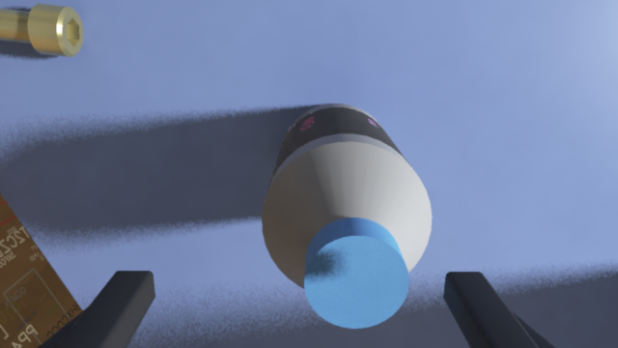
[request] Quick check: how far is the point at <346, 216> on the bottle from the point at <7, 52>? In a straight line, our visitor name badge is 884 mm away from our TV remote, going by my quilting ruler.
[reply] 220 mm
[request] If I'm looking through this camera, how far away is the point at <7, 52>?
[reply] 245 mm
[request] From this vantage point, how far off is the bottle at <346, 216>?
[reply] 140 mm
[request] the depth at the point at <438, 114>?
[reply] 252 mm
